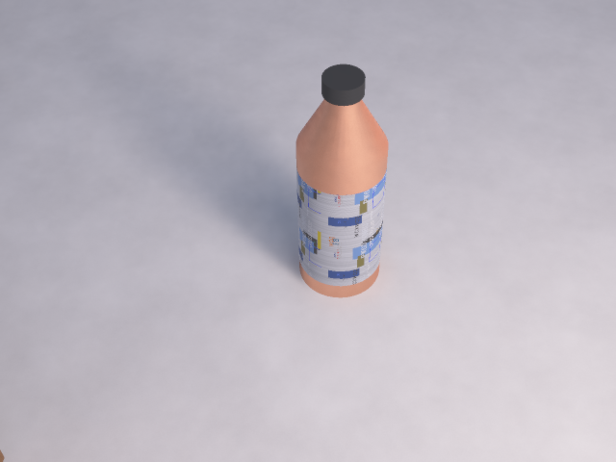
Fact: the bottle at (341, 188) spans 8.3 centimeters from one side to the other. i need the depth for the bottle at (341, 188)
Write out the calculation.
Real size = 8.3 cm (your figure)
Edges: (296, 180), (385, 180)
Size in pixels = 385 - 296 = 89 px
Focal length ≈ 850 px
Distance = focal length * real size / size in pixels = 850 * 8.3 / 89 = 79.3 cm
